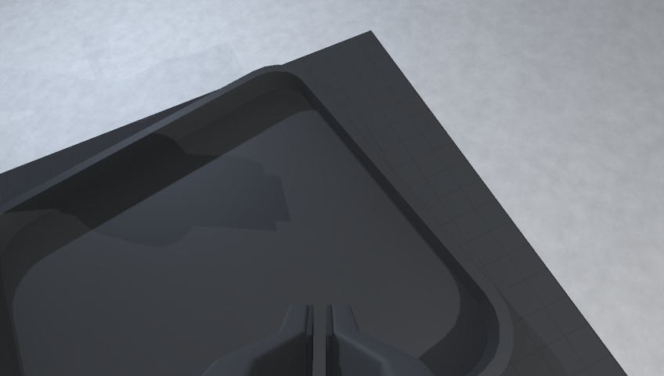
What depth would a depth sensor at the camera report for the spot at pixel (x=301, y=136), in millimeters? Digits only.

303

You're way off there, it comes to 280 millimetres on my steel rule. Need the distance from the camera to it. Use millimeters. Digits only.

280

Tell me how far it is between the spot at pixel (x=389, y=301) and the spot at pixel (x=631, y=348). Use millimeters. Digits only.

1108

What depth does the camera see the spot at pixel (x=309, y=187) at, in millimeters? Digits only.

259

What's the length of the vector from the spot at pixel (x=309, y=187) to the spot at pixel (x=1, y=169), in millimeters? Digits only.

1710

